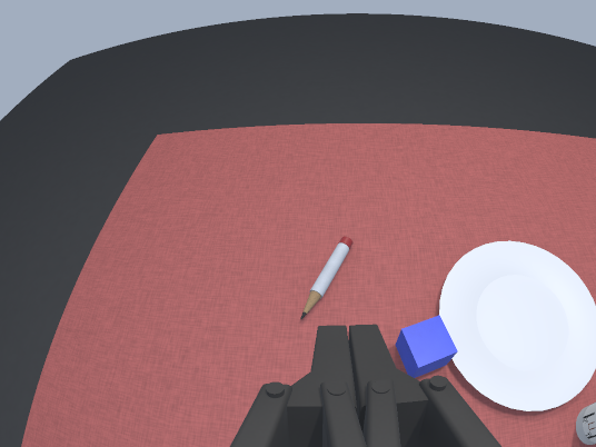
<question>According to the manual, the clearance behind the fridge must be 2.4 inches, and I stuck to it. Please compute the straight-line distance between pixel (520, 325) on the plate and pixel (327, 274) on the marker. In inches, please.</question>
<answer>10.3 inches.</answer>
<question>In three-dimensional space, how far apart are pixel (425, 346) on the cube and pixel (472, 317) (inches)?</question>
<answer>3.9 inches.</answer>
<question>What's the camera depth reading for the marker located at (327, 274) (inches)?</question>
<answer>16.8 inches.</answer>
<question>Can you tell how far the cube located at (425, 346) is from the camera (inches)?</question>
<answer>12.6 inches.</answer>
